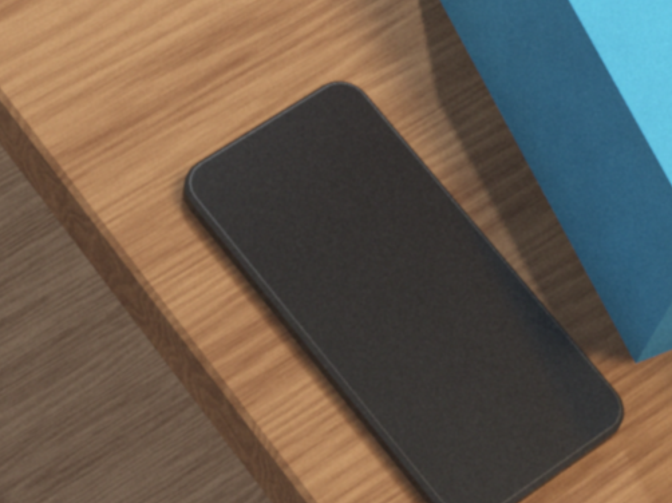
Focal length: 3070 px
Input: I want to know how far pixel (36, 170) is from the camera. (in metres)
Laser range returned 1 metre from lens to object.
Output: 1 metre
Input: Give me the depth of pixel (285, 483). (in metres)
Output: roughly 0.956 metres
